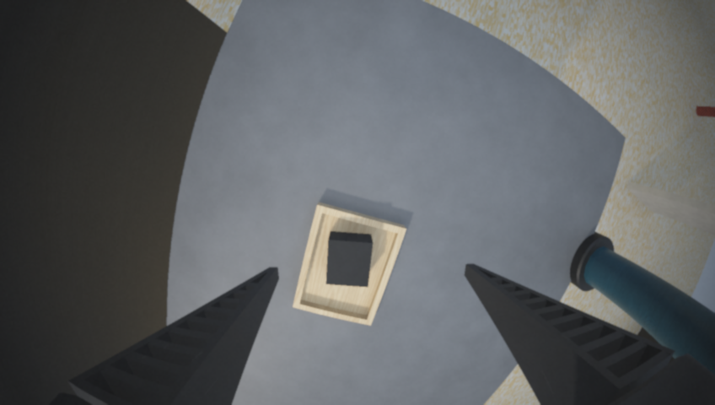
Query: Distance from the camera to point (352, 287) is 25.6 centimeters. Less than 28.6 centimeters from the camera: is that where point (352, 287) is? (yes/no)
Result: yes
